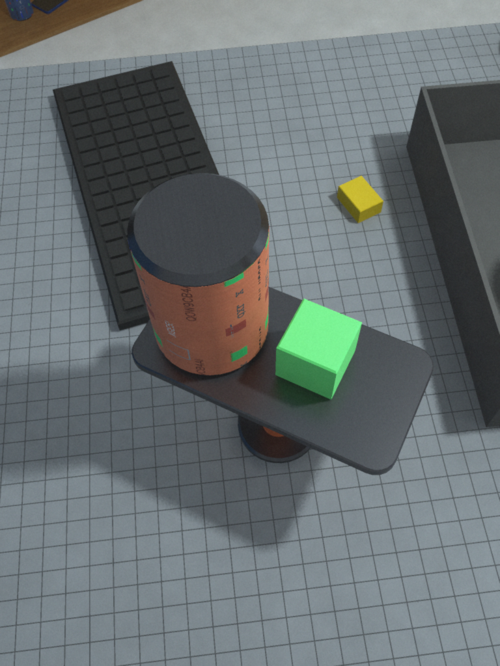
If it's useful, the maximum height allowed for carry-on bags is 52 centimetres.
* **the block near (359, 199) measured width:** 4 centimetres
